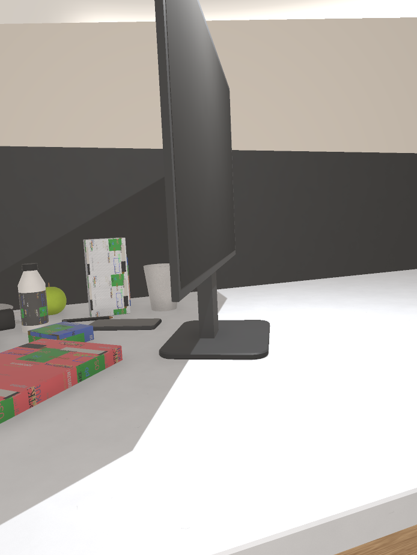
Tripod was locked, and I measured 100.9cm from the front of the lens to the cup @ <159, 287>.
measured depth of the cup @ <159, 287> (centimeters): 100.9
